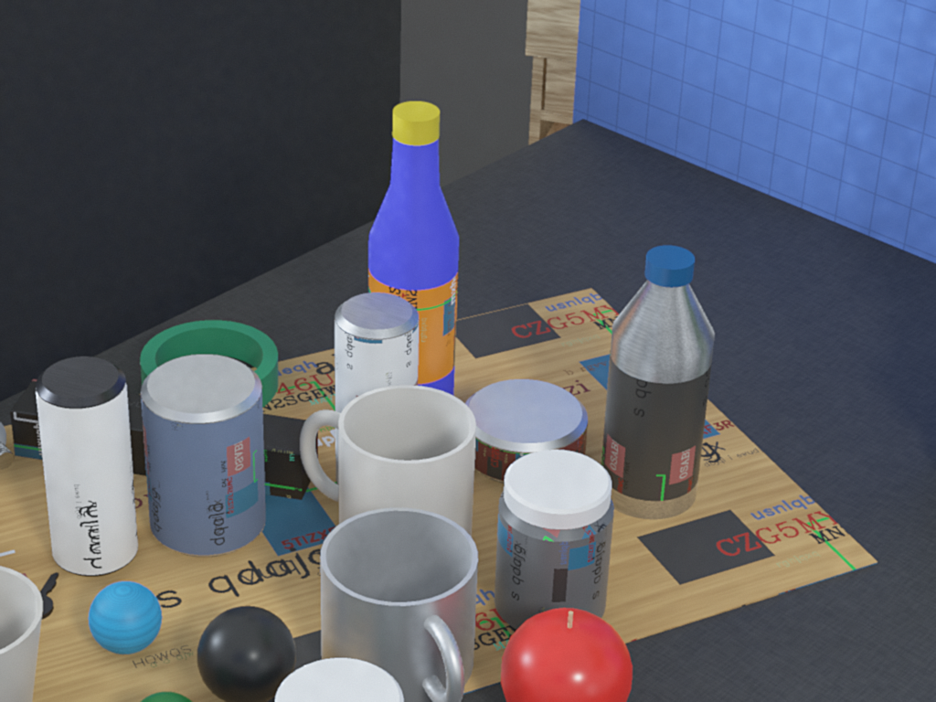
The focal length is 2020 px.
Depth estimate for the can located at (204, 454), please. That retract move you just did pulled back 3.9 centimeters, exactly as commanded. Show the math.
Actual size ≈ 12.7 cm
Endpoints: (200, 354), (206, 556)
Size in the image = sqrt((206 - 200)^2 + (556 - 354)^2) = 202 px
Depth = focal length * actual size / size in the image = 2020 * 12.7 / 202 = 127.0 cm
